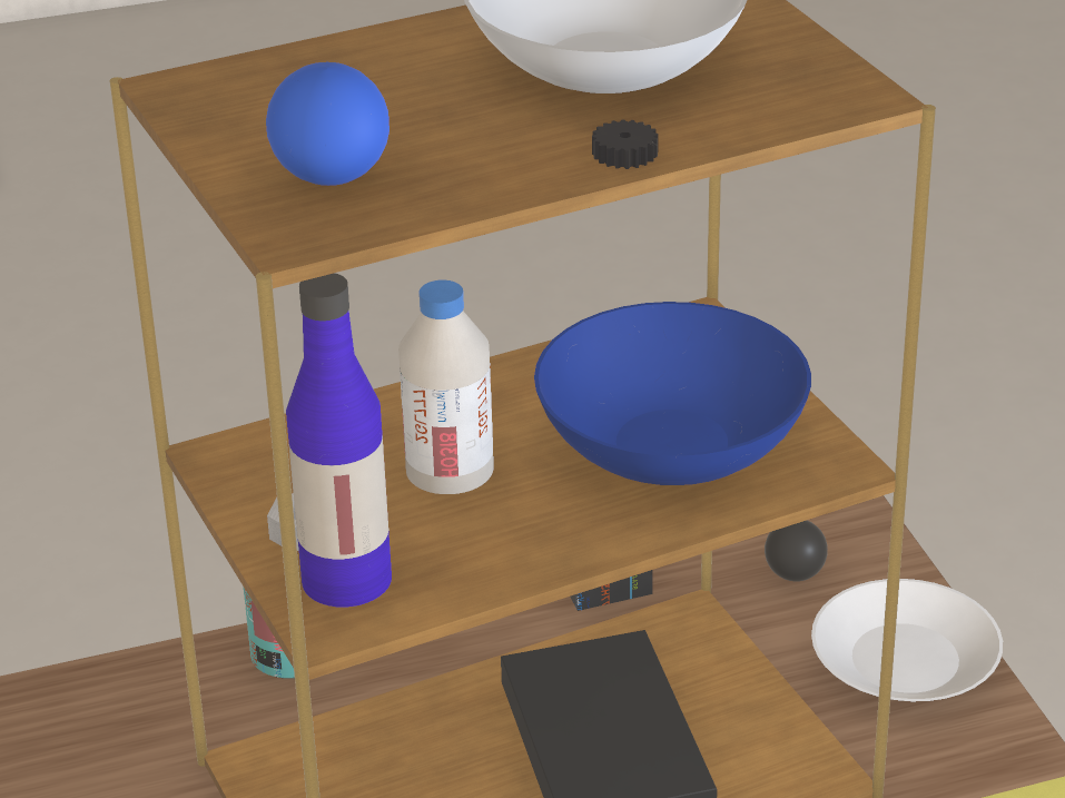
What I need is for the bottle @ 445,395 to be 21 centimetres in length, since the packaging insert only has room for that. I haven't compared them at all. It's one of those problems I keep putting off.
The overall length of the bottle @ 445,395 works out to 16 centimetres.
